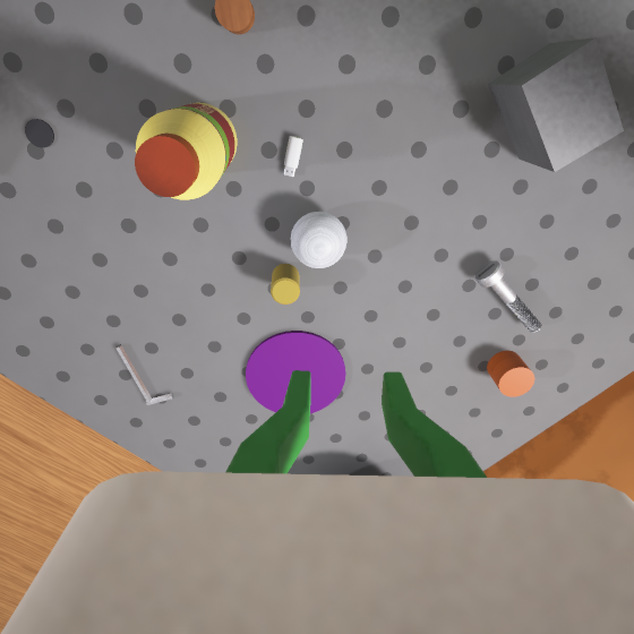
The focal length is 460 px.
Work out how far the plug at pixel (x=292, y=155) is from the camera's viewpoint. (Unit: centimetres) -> approx. 33.8 cm
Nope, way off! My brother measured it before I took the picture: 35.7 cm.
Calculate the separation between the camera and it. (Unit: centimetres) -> 35.7 cm
